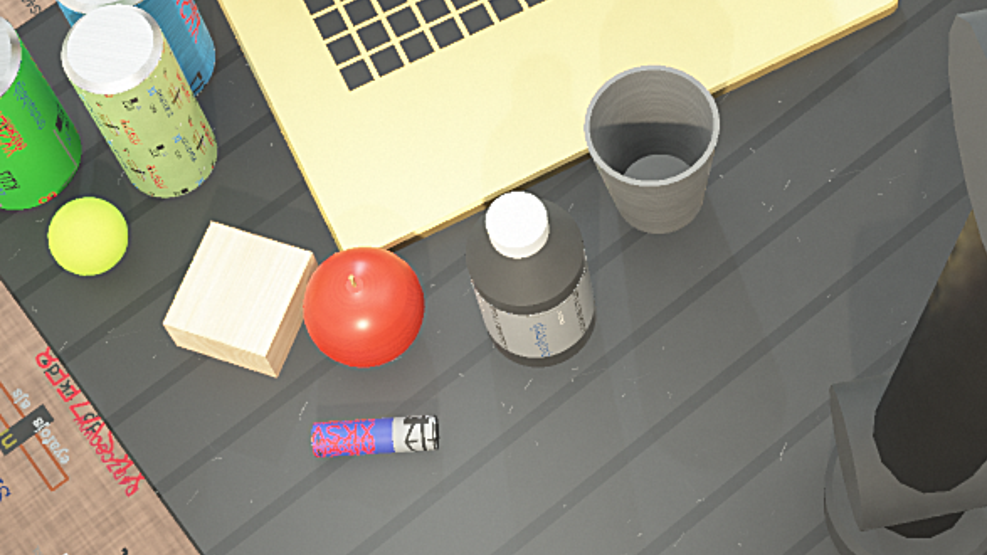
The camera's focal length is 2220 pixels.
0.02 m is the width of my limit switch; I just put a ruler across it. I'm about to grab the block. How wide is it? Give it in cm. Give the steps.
Distance from the camera ≈ 119.8 cm
Endpoints: (184, 279), (303, 317)
Size in the image = √((303 − 184)² + (317 − 279)²) = 125 px
True size = distance from the camera × size in the image ÷ focal length = 119.8 × 125 ÷ 2220 = 6.7 cm
